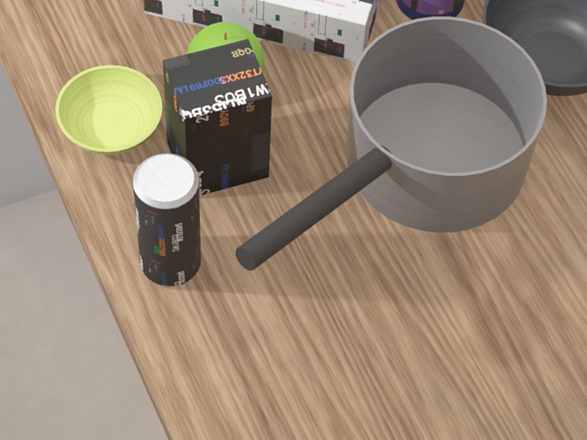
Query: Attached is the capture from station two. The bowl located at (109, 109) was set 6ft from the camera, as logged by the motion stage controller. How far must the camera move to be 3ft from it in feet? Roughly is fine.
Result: 3ft
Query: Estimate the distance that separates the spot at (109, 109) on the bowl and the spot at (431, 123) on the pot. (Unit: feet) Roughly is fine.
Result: 1ft
